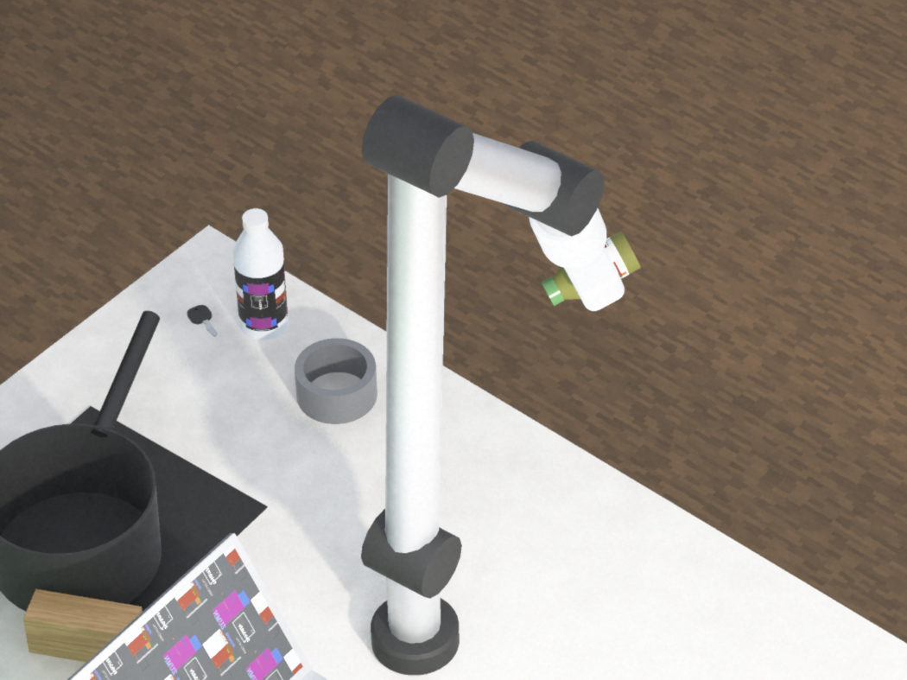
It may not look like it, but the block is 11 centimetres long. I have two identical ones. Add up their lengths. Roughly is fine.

22 centimetres

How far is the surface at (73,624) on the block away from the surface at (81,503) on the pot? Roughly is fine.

approximately 24 centimetres

